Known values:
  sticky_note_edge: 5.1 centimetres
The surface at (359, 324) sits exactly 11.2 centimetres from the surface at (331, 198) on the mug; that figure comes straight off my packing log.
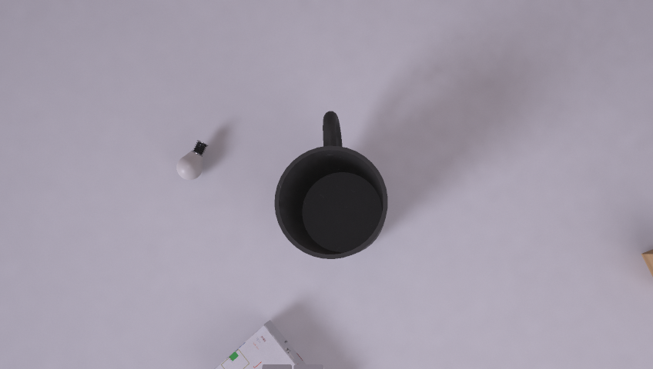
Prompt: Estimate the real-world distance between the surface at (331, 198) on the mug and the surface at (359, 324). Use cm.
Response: 11.2

